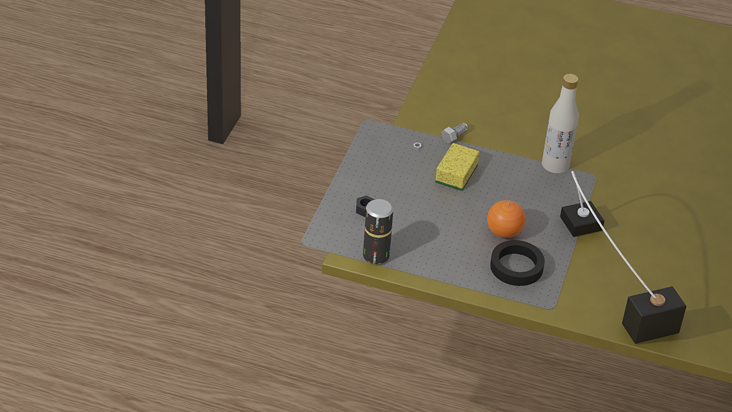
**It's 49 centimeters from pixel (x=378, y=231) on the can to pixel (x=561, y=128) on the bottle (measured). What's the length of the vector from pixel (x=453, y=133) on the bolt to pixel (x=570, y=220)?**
It comes to 35 centimeters.

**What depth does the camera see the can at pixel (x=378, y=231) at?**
298 centimeters.

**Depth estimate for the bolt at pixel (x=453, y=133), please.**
It's 332 centimeters away.

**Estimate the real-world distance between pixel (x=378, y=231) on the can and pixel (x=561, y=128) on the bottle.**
It comes to 49 centimeters.

